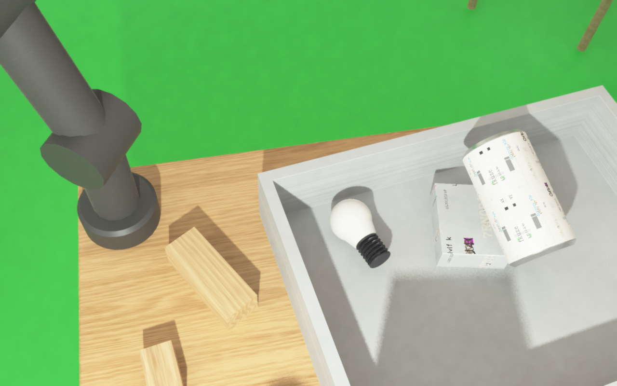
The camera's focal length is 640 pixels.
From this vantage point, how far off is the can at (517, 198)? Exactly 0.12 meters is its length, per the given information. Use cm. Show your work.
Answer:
True size: about 12.0 cm (from the question)
Edge pixels: (491, 136), (545, 257)
Size in pixels = sqrt((545 - 491)^2 + (257 - 136)^2) = 133 px
Distance = focal length * true size / size in pixels = 640 * 12.0 / 133 = 57.7 cm
